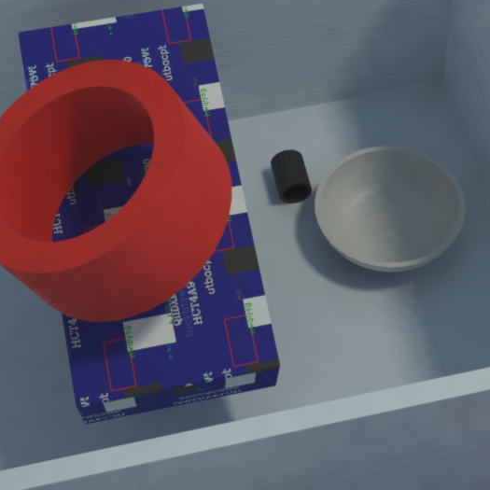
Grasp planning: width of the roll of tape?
9.9 cm

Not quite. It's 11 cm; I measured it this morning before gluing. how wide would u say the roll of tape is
11 cm

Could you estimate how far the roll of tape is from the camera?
63.8 cm

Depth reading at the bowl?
79.8 cm

